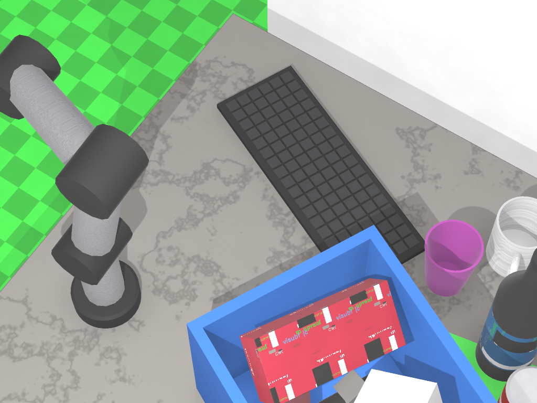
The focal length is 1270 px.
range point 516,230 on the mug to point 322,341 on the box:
0.44 meters
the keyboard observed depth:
1.82 meters
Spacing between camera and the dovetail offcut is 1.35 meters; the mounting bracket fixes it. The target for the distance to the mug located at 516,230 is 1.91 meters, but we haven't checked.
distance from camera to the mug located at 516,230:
1.78 meters
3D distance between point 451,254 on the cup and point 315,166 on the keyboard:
0.24 meters
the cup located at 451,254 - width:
0.08 meters
